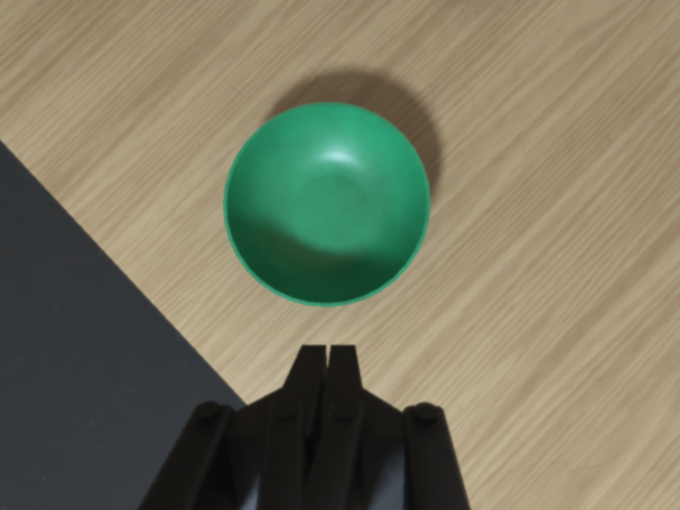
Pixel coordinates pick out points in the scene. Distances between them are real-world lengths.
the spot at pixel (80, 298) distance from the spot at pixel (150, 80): 1038 mm
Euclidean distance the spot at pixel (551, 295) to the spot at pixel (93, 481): 1317 mm
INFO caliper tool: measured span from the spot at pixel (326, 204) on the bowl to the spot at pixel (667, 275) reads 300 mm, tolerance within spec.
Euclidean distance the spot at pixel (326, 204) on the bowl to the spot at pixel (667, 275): 300 mm
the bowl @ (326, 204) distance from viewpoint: 375 mm
